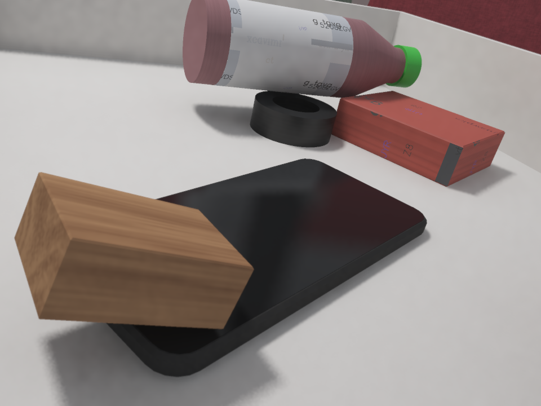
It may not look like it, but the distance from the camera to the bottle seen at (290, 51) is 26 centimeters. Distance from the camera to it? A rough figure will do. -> Depth: 26 centimeters.
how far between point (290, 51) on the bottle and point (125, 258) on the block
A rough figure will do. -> I get 19 centimeters.
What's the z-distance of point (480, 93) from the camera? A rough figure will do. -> That's 34 centimeters.
